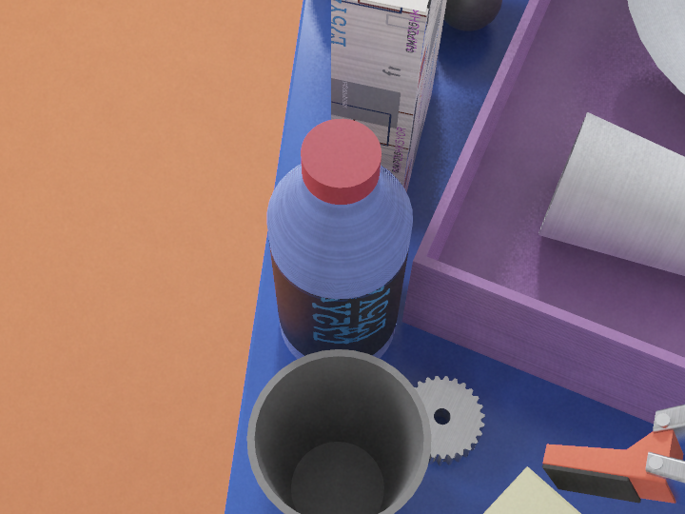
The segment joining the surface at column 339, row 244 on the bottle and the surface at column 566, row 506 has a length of 5.1 inches.
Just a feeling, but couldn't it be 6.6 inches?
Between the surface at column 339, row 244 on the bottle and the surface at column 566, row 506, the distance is 5.1 inches.
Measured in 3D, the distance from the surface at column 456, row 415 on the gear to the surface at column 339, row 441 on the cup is 2.3 inches.
